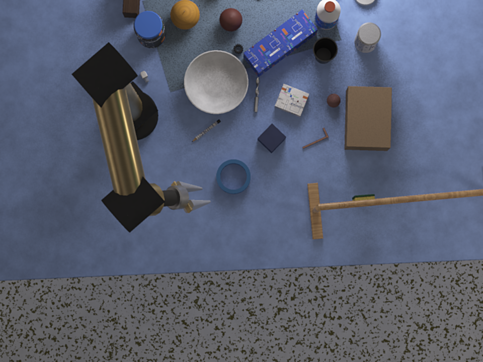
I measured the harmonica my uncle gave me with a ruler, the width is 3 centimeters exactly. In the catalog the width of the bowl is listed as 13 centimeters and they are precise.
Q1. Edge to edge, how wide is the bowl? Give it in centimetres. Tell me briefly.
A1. 13 centimeters wide.

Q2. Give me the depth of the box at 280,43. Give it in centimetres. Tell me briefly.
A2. It's 263 centimeters away.

